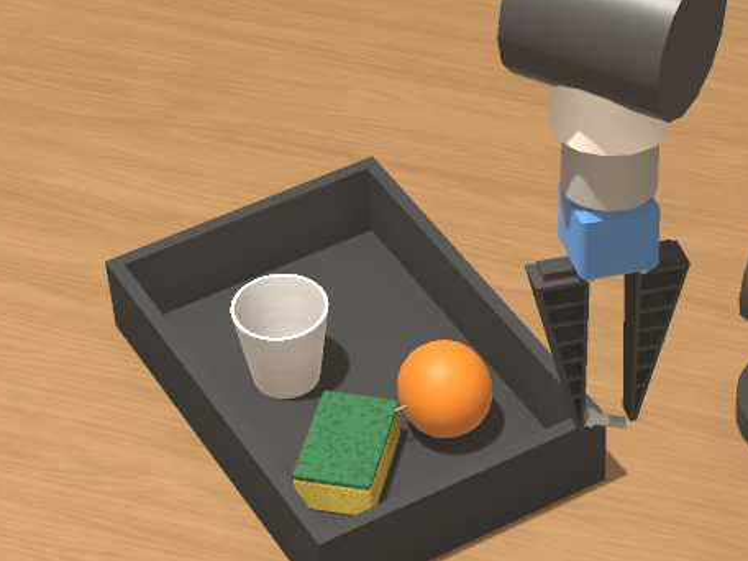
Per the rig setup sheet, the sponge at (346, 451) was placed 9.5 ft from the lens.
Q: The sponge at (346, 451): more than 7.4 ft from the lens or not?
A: yes
